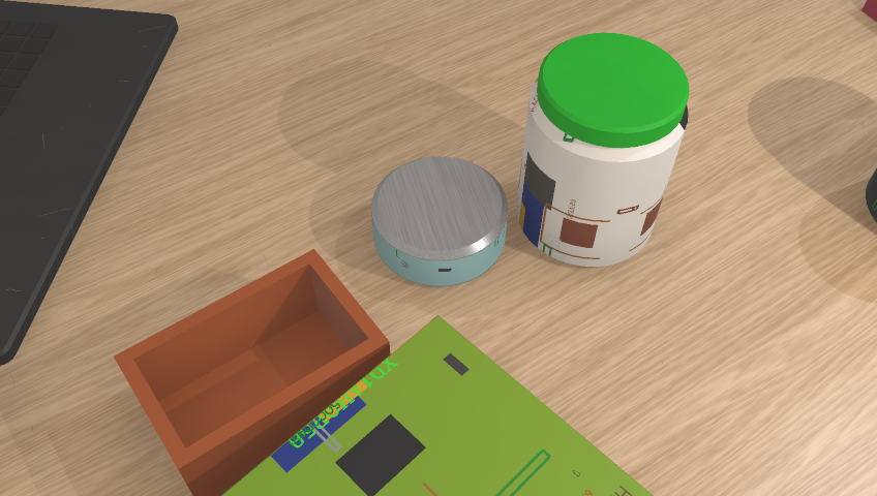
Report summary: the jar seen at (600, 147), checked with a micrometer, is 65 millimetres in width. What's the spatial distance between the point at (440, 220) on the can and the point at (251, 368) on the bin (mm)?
107 millimetres
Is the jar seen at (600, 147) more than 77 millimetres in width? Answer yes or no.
no
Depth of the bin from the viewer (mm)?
370 millimetres
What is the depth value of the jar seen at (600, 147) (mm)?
347 millimetres
